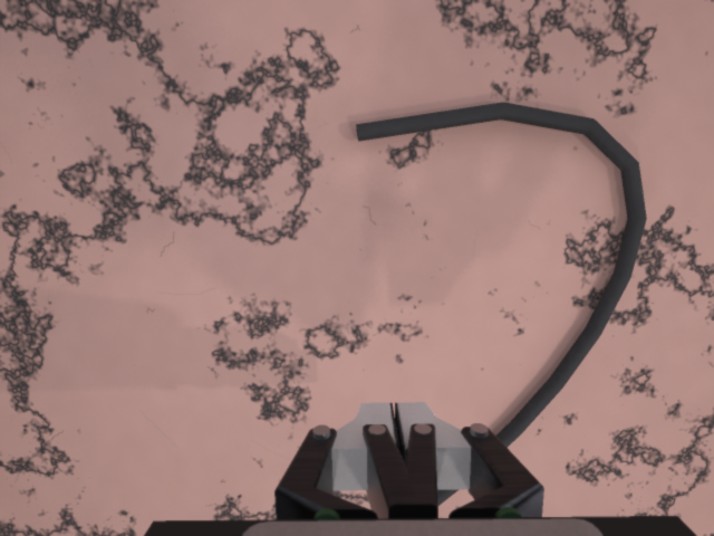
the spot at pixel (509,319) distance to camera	15 centimetres
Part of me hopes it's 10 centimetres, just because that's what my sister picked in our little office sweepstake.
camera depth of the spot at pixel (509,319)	15 centimetres
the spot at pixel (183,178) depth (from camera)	14 centimetres
